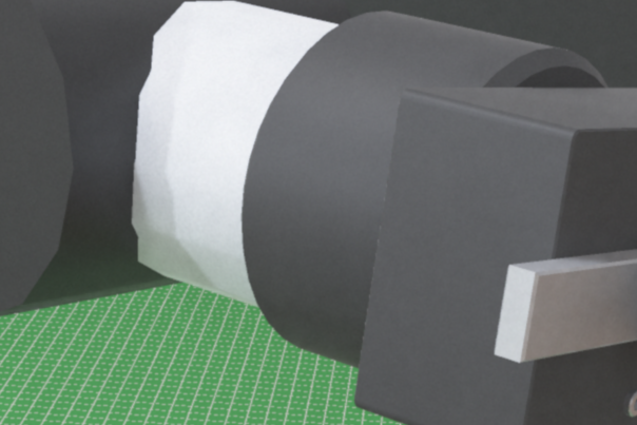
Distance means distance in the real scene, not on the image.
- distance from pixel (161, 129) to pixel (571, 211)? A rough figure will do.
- Around 11 centimeters
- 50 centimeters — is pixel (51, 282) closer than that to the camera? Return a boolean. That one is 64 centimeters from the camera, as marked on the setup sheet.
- False
